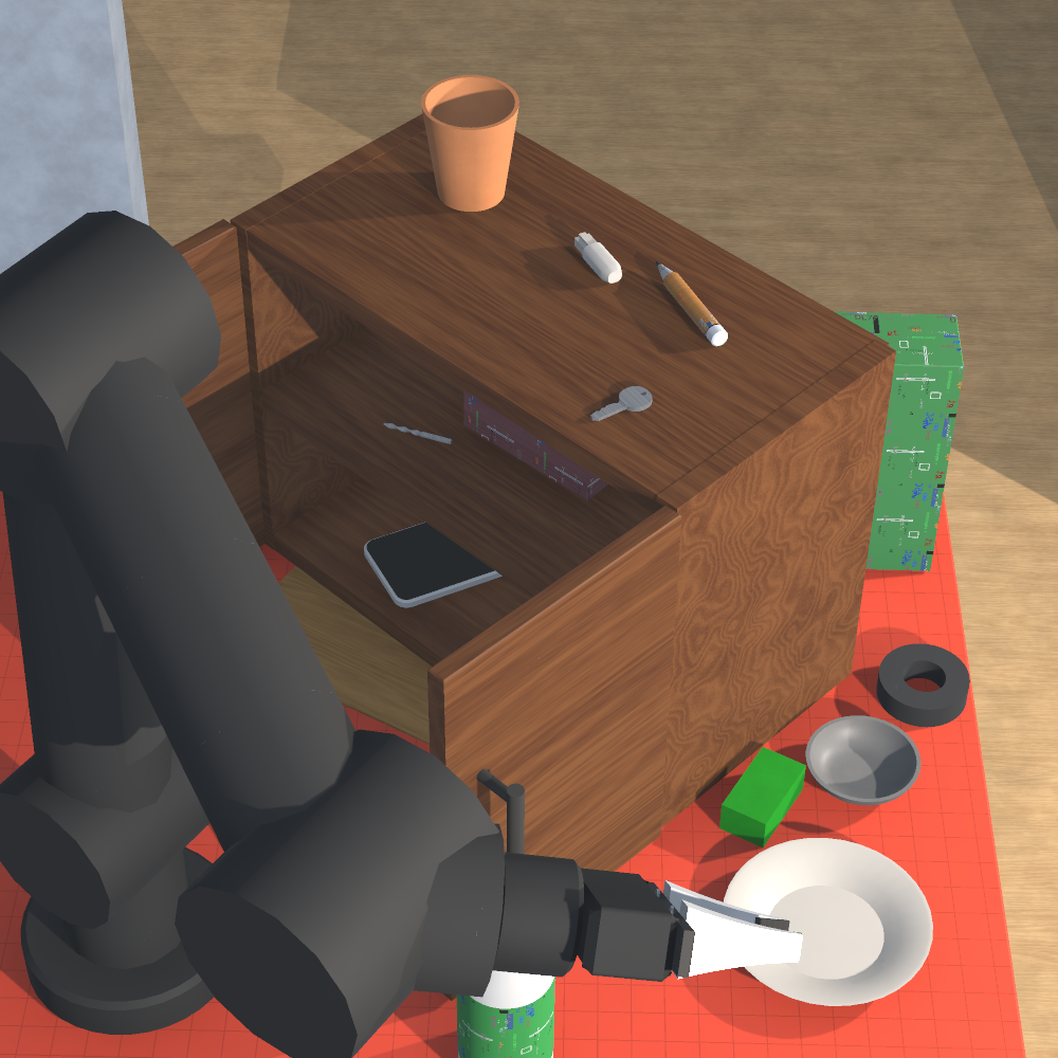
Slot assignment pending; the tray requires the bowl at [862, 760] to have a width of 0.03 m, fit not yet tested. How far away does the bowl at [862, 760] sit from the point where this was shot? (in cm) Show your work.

Actual size: about 8.1 cm
Edges: (806, 760), (919, 760)
Size in pixels = 919 - 806 = 113 px
Focal length: about 2480 px
Distance = focal length * actual size / size in pixels = 2480 * 8.1 / 113 = 177.8 cm
